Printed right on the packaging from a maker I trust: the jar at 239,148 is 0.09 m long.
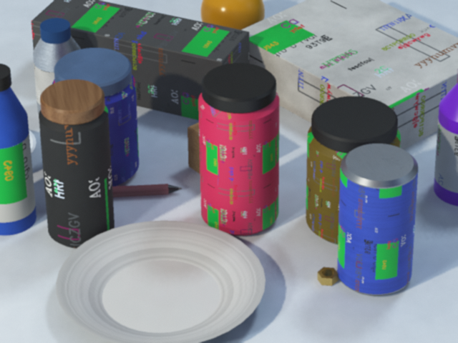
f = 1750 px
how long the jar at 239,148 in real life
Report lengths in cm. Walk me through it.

Actual size ~ 9.0 cm, as given
Answer: 9.0 cm
